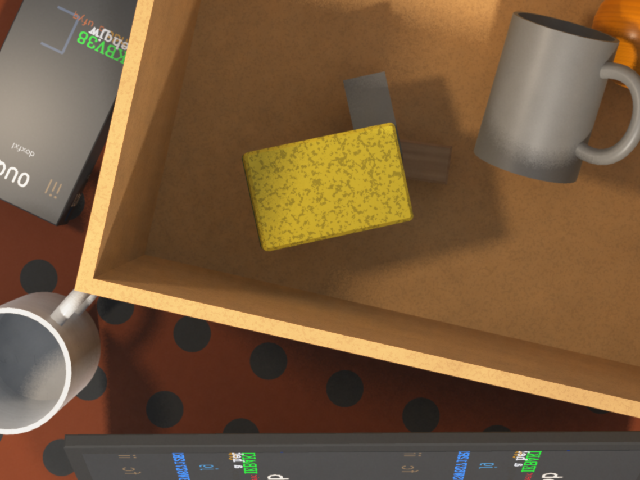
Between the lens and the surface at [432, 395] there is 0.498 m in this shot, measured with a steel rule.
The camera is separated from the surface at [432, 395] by 0.498 m.
